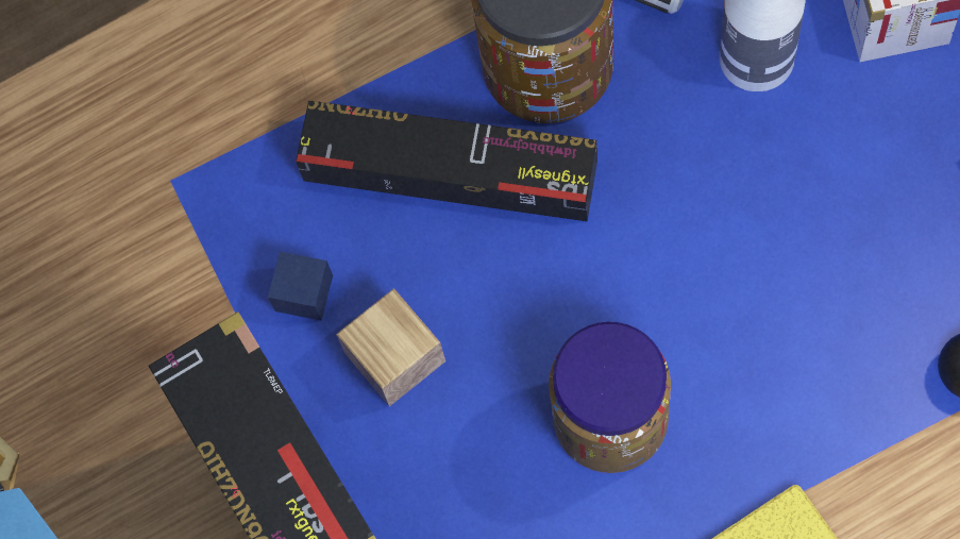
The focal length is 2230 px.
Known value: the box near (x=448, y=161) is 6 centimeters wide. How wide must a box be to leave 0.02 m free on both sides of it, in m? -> 0.1 m
